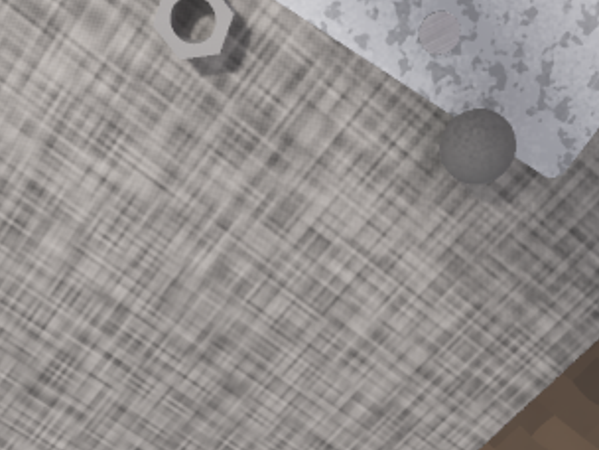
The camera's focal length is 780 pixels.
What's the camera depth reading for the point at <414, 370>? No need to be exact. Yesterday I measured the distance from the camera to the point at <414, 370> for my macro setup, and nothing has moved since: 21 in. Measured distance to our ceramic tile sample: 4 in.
21 in
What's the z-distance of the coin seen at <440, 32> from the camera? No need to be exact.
About 18 in
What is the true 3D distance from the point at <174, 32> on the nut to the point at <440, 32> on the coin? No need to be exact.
About 6 in
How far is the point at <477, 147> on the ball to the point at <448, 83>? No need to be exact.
About 2 in
